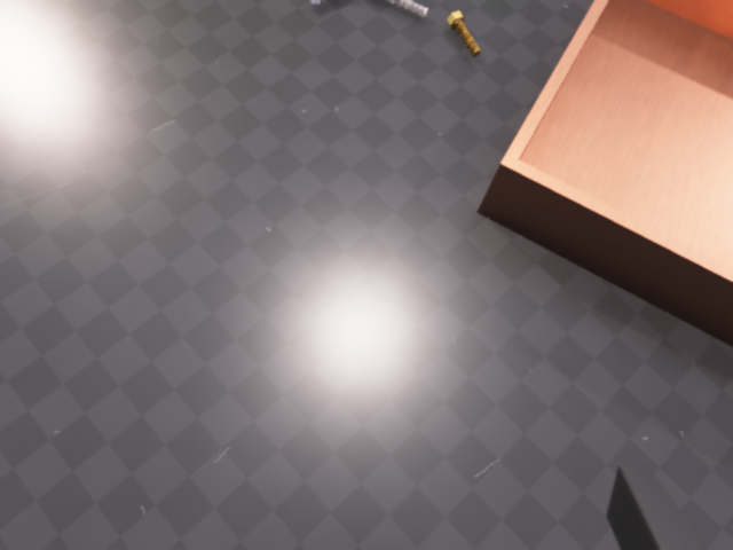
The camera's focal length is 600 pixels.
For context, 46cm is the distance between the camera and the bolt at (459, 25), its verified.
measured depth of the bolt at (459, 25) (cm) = 46
